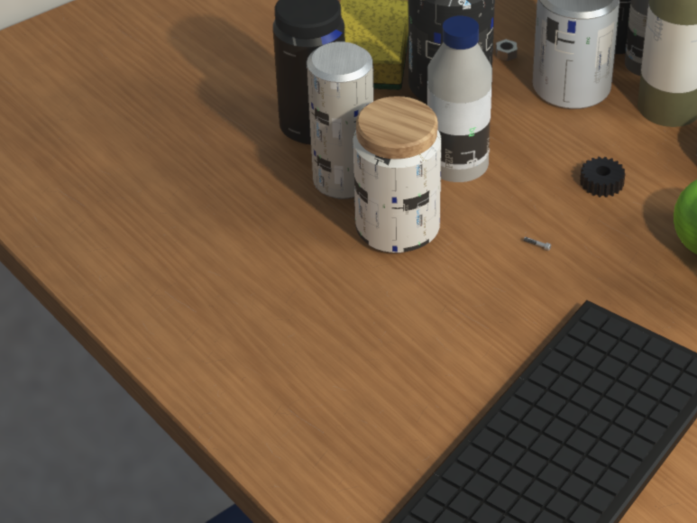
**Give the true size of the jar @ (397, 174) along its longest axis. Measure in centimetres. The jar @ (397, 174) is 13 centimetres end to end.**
13 centimetres

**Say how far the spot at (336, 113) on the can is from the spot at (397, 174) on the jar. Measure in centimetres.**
about 9 centimetres

